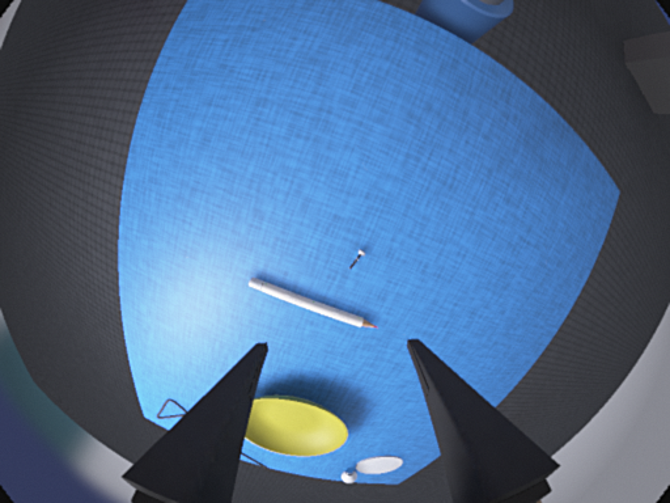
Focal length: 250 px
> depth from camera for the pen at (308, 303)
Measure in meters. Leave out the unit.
0.252
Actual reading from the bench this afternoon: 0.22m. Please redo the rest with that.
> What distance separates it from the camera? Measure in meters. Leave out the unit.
0.22
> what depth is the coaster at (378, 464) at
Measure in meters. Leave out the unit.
0.339
